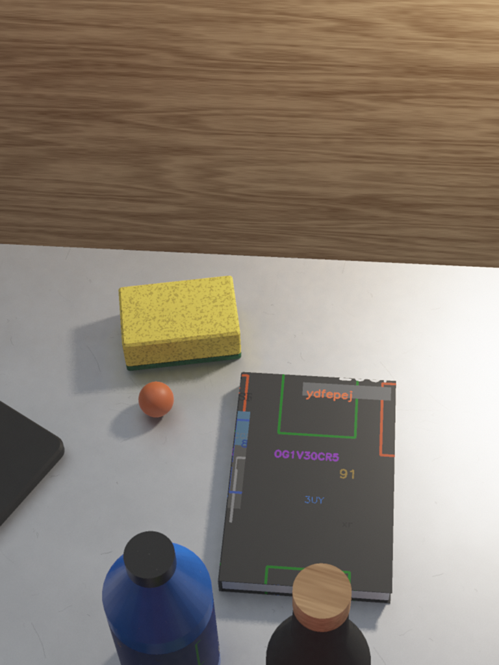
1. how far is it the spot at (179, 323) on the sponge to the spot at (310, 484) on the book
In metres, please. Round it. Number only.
0.17
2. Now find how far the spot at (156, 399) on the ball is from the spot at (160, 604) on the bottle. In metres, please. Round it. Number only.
0.25
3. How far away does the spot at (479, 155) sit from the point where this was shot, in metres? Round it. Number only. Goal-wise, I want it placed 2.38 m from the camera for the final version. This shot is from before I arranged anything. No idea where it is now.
1.26
